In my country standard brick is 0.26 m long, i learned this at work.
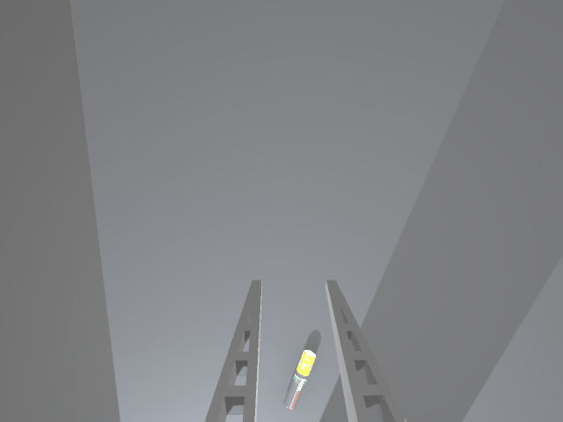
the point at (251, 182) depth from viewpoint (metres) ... 0.283
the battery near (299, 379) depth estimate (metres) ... 0.246
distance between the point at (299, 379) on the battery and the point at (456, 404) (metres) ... 0.12
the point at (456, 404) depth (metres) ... 0.24
